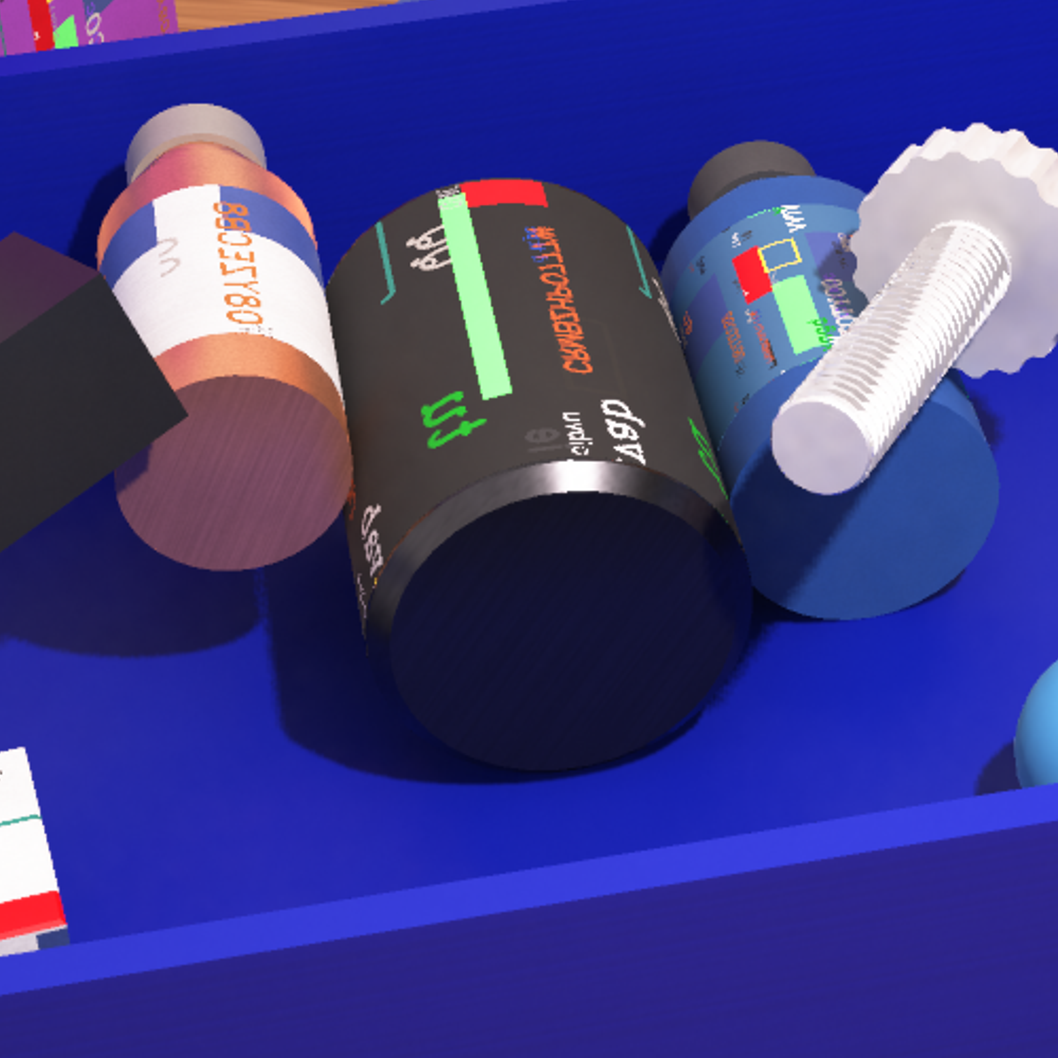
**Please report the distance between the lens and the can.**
28.6in

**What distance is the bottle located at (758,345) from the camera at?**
31.4in

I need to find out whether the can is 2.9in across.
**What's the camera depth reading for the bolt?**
29.6in

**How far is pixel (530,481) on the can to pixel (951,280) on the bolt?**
3.5in

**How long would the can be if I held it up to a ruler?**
4.9in

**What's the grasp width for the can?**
2.8in

